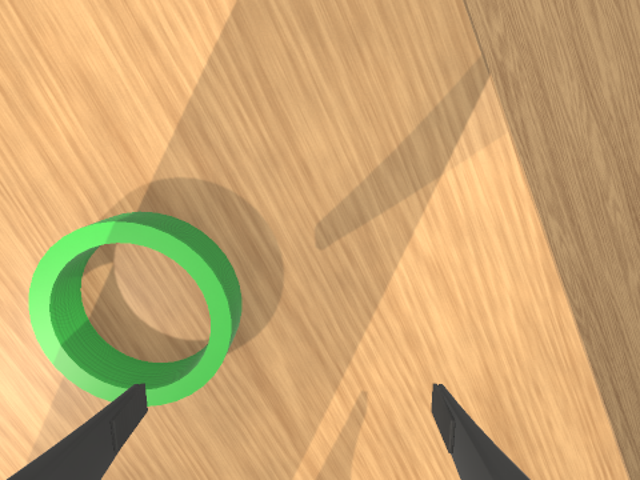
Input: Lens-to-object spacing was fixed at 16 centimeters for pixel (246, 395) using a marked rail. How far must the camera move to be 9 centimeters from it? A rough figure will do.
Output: 7 centimeters
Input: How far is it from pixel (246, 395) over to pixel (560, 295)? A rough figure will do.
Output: 13 centimeters
